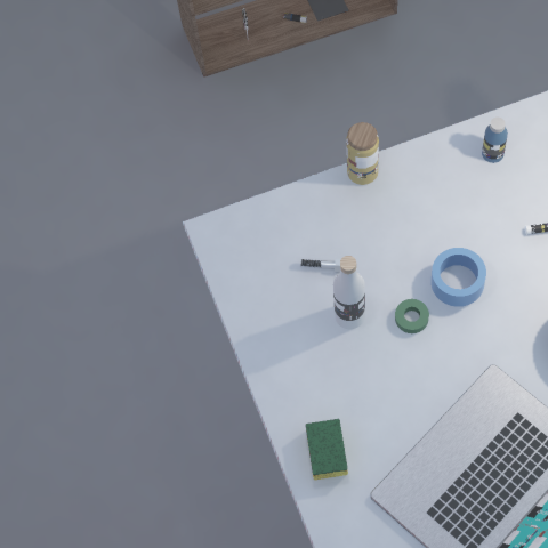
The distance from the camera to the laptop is 8 feet.
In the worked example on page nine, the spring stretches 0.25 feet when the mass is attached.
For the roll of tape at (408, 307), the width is 0.2 feet.
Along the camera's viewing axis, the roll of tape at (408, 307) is 8.4 feet out.
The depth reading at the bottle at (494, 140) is 8.7 feet.
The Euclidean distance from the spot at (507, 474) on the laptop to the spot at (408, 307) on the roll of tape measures 1.3 feet.
